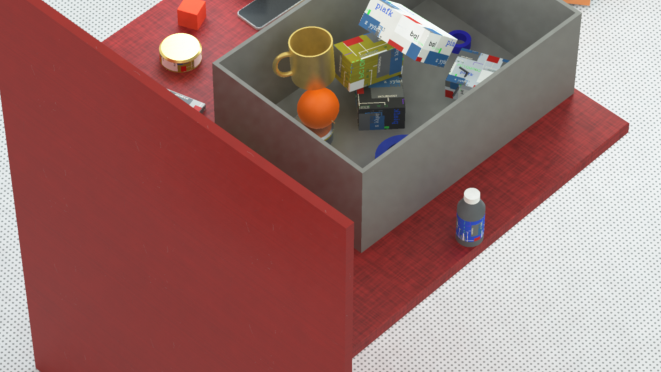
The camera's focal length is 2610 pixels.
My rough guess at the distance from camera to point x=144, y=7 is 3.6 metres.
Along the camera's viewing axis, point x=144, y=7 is 6.55 metres out.
